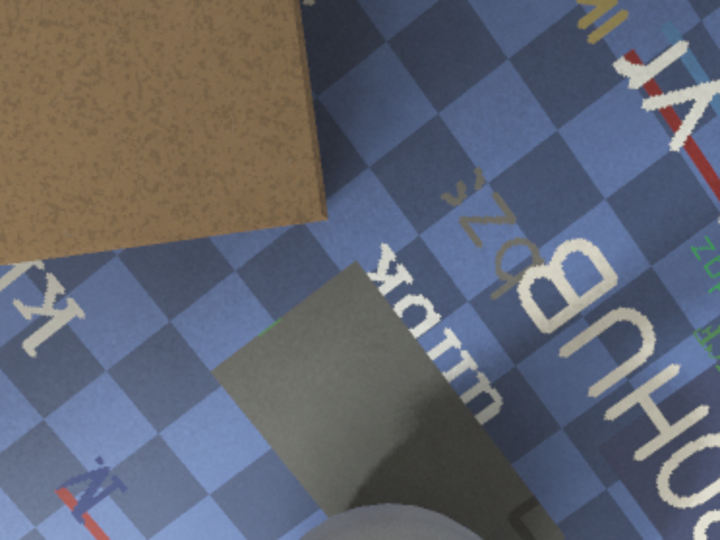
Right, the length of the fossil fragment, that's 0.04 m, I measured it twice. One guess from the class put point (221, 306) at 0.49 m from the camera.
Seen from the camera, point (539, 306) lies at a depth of 0.14 m.
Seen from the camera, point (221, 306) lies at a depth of 0.14 m.
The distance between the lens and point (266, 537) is 0.14 m.
